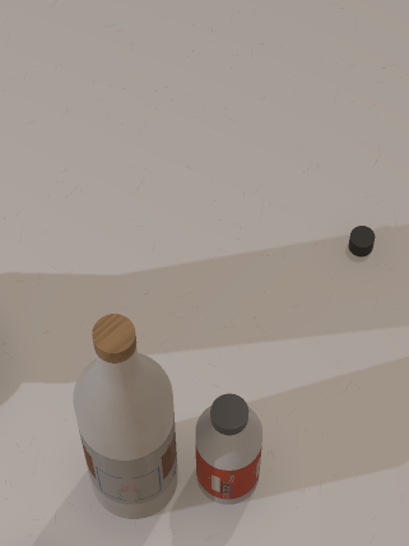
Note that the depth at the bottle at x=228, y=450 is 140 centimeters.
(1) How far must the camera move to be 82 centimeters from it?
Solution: 58 centimeters.
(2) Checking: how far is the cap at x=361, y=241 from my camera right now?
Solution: 164.2 centimeters.
